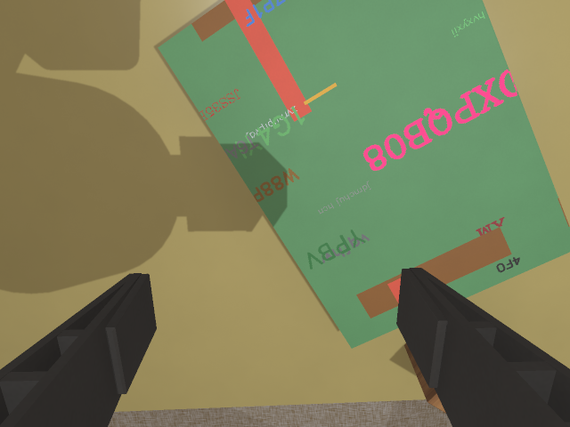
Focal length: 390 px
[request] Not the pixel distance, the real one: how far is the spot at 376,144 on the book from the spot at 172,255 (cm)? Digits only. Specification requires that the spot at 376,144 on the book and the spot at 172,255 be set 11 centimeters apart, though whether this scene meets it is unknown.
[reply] 14.9
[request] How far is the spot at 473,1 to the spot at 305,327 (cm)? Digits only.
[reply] 21.5
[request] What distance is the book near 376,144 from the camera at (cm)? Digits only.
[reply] 20.5
